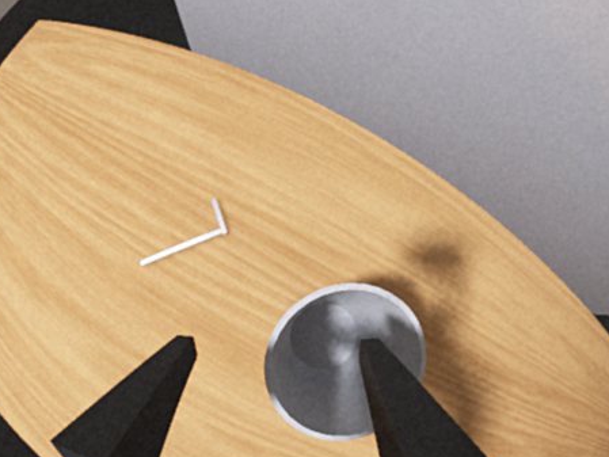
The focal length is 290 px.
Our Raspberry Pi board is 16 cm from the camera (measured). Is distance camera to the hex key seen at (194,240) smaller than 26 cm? Yep.
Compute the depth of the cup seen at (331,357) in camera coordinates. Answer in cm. Approx. 21 cm.
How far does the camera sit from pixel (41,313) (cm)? Approx. 20 cm.
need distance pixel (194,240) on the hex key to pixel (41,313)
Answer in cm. Approx. 20 cm.
